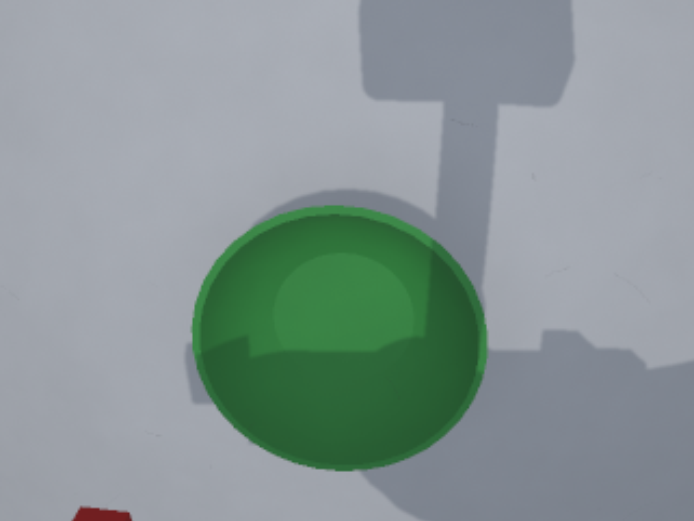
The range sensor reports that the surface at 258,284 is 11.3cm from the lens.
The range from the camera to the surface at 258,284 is 11.3cm.
